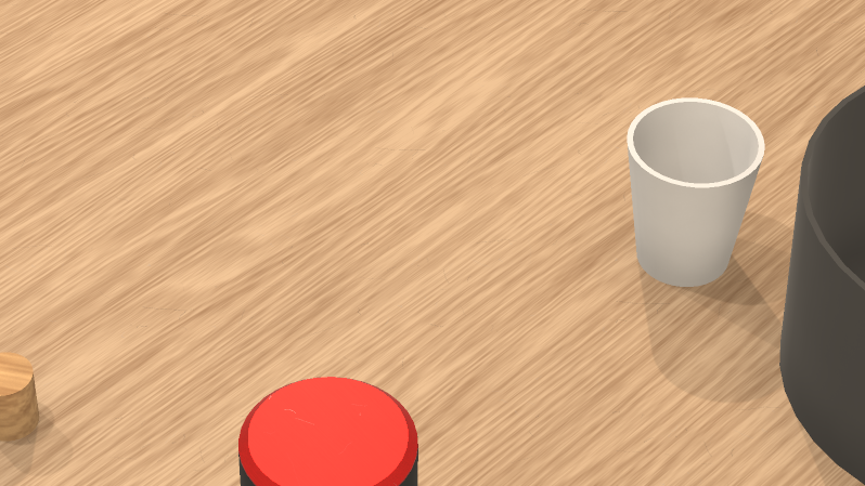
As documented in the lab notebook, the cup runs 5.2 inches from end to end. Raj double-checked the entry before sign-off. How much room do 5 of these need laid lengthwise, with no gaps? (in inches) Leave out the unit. 26
